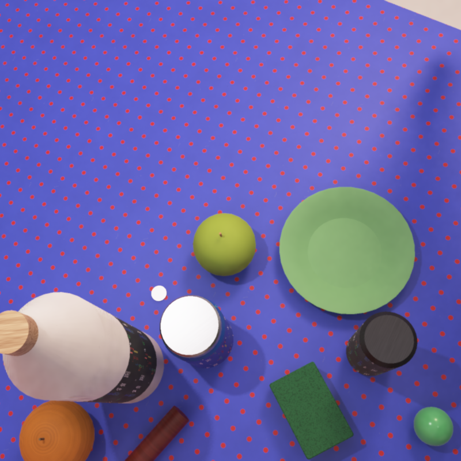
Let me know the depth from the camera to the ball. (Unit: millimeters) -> 577 mm
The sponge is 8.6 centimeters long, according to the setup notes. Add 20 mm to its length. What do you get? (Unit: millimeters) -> 106 mm
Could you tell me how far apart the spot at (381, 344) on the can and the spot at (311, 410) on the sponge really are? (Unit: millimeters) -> 130 mm
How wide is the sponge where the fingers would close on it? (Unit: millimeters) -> 55 mm
